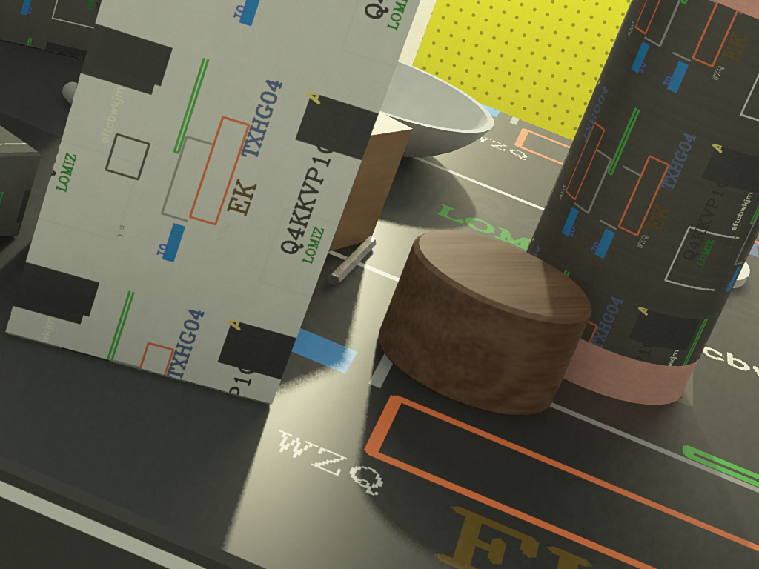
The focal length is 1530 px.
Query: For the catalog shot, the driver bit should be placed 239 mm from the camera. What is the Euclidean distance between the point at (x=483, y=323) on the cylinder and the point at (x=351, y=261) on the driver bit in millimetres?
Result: 88 mm
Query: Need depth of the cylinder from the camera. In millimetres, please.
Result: 442 mm
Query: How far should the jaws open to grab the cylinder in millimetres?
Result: 57 mm
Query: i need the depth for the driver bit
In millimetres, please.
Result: 518 mm
